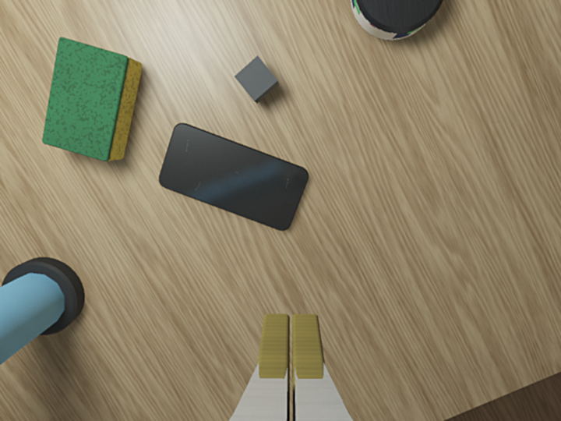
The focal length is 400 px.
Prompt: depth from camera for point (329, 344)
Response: Looks like 469 millimeters.

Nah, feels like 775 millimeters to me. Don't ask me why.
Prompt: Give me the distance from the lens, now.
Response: Approximately 469 millimeters.

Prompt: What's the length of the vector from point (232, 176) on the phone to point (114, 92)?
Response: I'd say 142 millimeters.

